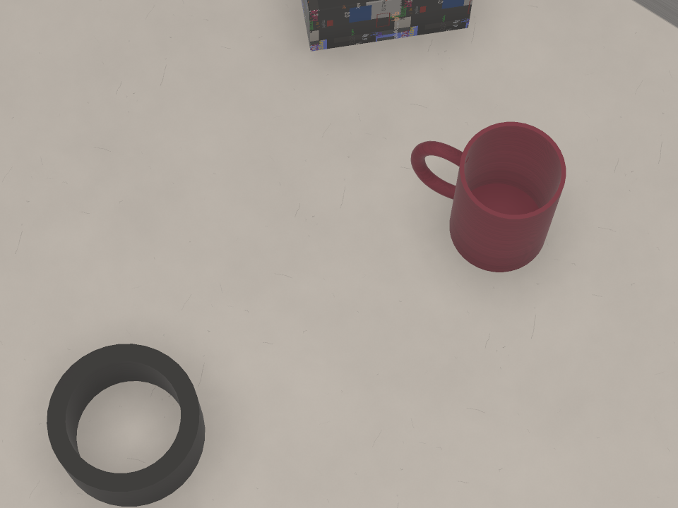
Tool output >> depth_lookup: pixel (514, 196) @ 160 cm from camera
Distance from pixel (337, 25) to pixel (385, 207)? Roughly 19 cm
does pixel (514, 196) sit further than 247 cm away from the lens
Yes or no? No
